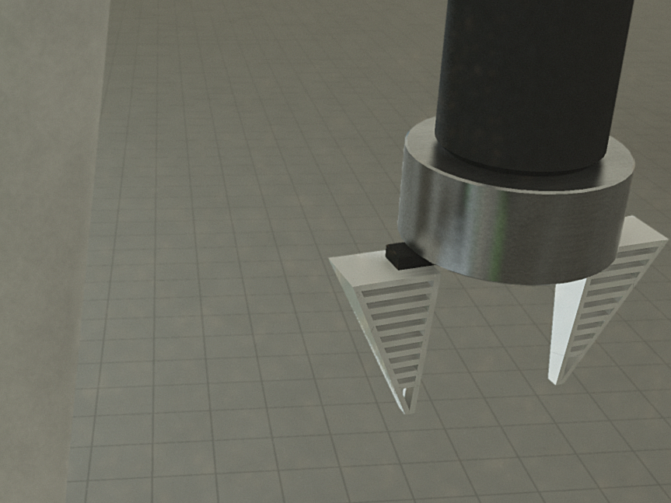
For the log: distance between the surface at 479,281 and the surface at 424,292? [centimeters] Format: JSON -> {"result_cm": 73.3}
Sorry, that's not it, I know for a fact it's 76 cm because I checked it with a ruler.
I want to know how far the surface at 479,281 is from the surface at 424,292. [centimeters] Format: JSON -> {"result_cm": 76}
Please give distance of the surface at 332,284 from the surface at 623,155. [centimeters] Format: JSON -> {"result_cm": 74.2}
